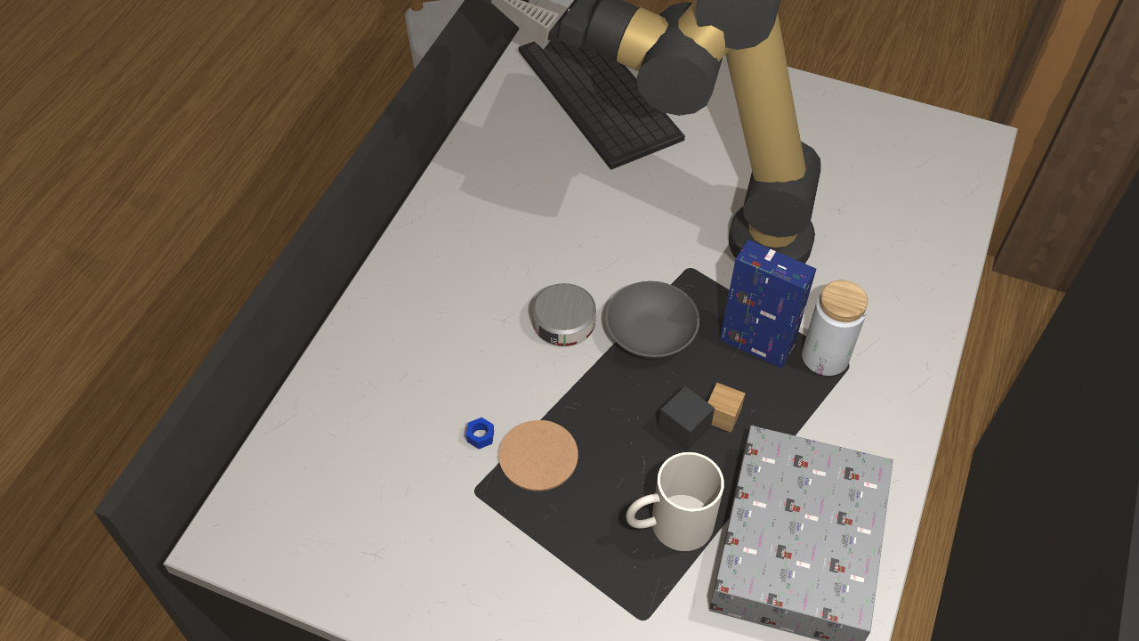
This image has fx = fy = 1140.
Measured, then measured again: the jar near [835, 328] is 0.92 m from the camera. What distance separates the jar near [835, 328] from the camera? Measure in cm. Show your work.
Depth = 92.0 cm (given)
Answer: 92.0 cm
